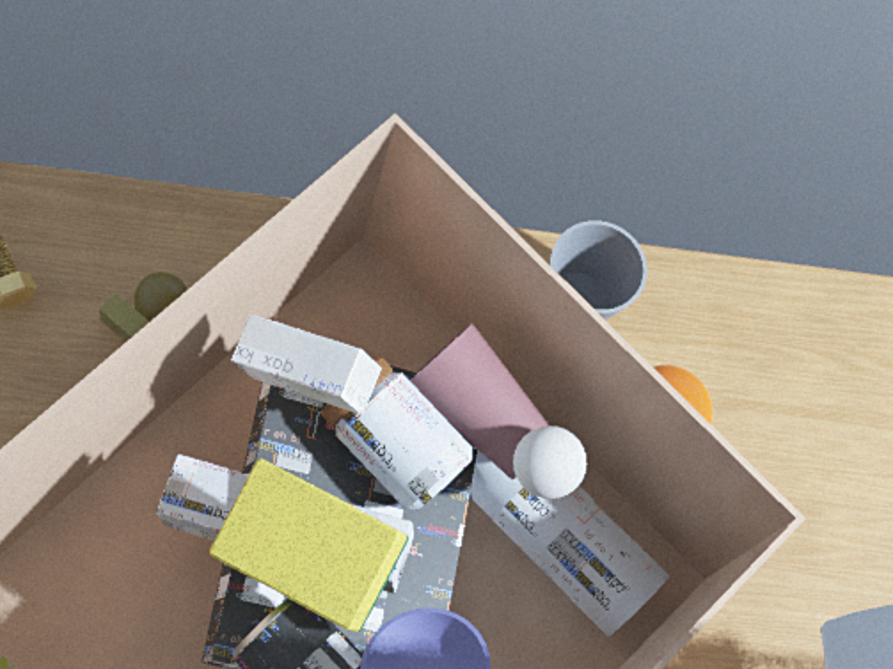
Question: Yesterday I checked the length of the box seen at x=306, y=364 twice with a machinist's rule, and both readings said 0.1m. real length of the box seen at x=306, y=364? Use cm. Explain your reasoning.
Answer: Physical size = 10.0 cm (as stated)
No estimate is needed, so the answer is 10.0 cm.
